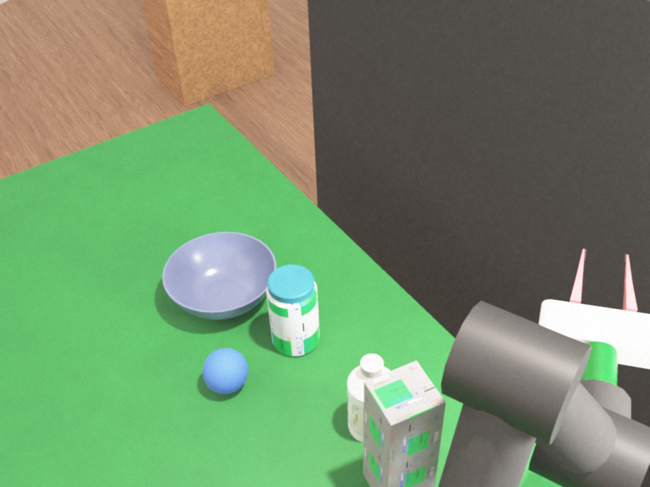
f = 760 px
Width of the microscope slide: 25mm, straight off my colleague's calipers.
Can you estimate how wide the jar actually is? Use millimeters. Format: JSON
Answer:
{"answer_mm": 73}
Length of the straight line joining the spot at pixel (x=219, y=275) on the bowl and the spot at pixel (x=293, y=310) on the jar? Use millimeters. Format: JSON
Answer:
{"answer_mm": 250}
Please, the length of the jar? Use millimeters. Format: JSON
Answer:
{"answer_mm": 144}
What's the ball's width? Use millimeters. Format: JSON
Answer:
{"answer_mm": 65}
